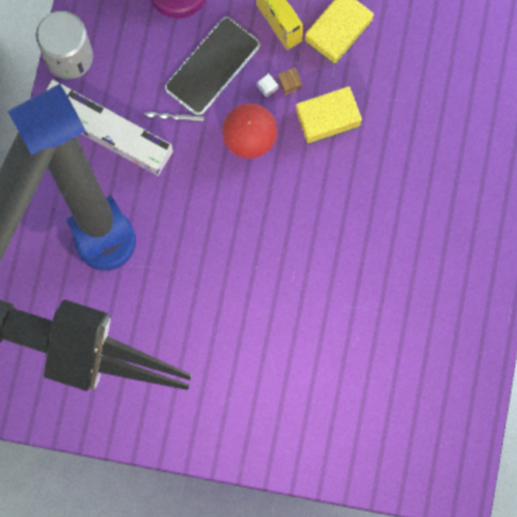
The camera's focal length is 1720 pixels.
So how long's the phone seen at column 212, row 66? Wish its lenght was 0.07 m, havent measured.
0.15 m end to end.
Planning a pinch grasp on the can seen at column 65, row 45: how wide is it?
Around 0.07 m, I'd say.
